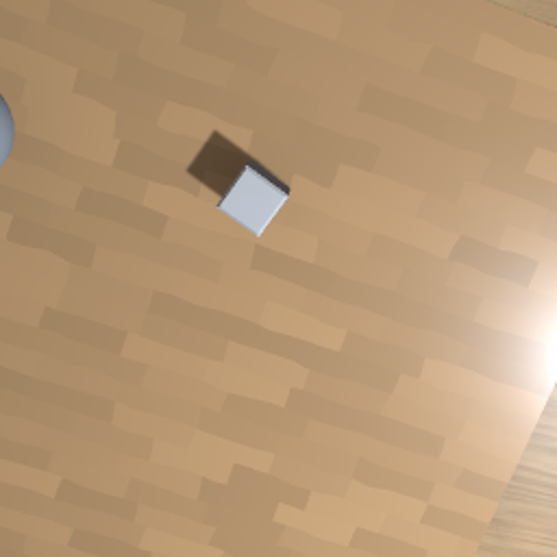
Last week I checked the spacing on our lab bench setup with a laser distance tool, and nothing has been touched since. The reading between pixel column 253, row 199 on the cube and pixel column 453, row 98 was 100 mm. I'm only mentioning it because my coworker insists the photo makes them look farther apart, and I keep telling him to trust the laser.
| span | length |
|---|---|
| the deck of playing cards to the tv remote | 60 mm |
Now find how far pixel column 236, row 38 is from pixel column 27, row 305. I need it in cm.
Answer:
16 cm
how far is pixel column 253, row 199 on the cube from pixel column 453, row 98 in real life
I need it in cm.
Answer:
10 cm
